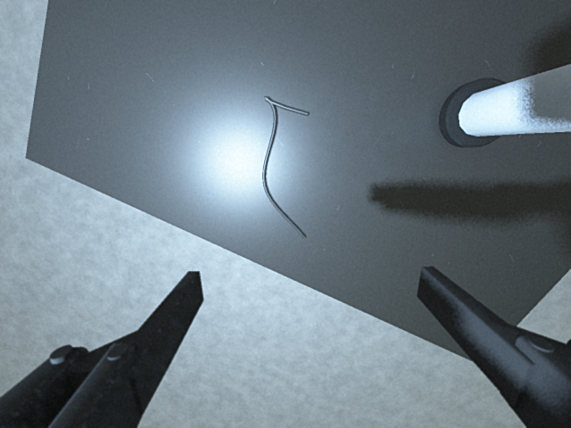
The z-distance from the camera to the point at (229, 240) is 41.4 cm.
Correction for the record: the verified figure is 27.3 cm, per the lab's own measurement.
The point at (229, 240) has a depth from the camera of 27.3 cm.
